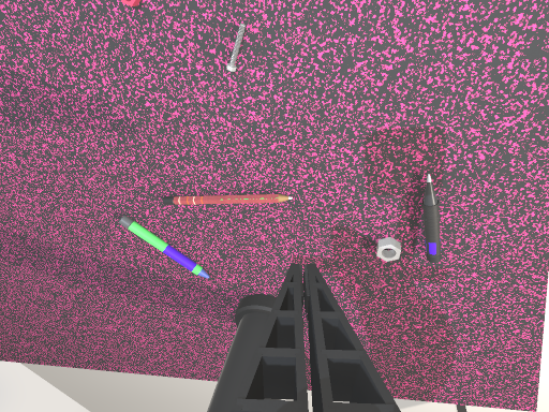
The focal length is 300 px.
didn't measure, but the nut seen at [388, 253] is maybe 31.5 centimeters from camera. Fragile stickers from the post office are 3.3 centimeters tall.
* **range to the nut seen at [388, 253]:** 27.9 centimeters.
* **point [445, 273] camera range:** 28.1 centimeters.
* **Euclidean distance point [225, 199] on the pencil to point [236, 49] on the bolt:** 13 centimeters.
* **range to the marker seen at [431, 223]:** 24 centimeters.
